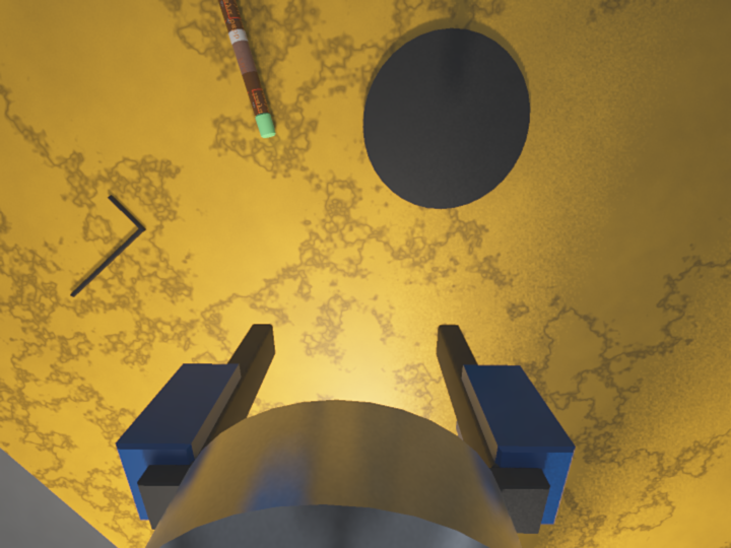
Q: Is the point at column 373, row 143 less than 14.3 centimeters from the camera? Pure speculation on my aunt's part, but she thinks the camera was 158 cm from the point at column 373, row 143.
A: no
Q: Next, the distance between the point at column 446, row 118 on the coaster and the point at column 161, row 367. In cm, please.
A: 27.8
